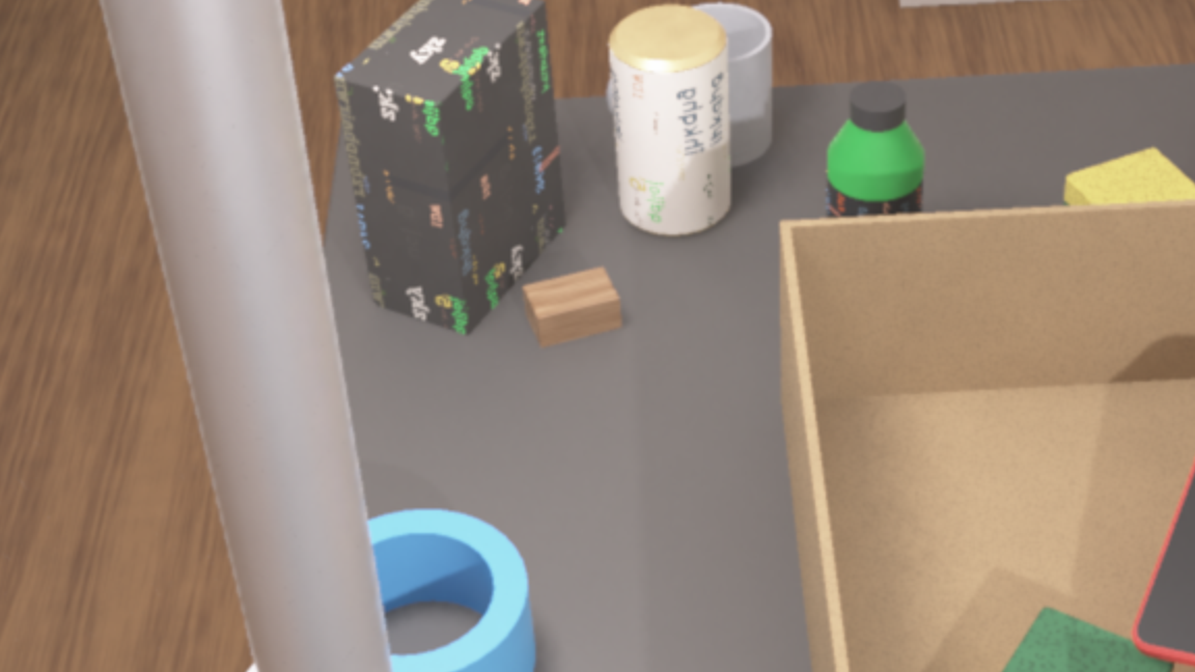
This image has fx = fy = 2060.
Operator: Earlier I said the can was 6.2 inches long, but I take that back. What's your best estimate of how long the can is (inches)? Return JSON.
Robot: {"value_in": 5.2}
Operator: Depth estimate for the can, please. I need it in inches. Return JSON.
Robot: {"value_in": 45.4}
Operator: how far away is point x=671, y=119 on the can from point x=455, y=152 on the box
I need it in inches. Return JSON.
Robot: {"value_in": 5.4}
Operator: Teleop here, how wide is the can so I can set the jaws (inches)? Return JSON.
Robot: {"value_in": 2.5}
